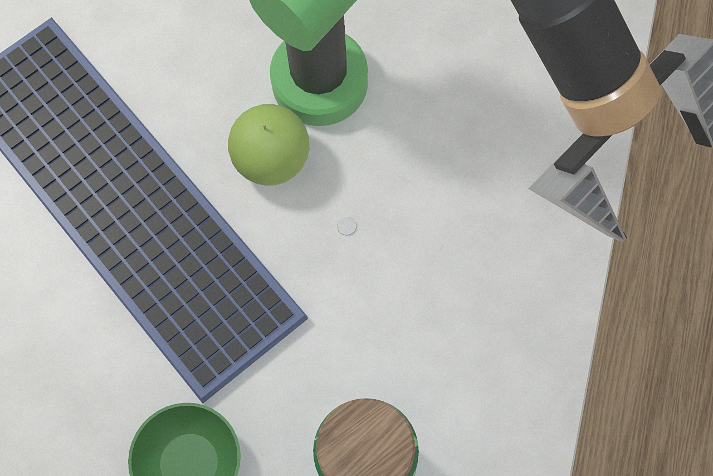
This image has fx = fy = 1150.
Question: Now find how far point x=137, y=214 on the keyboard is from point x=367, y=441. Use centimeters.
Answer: 35.8 centimetres.

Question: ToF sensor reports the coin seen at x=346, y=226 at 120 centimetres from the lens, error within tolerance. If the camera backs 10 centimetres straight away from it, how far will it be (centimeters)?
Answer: 130 centimetres.

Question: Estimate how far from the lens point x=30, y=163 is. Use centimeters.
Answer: 121.3 centimetres.

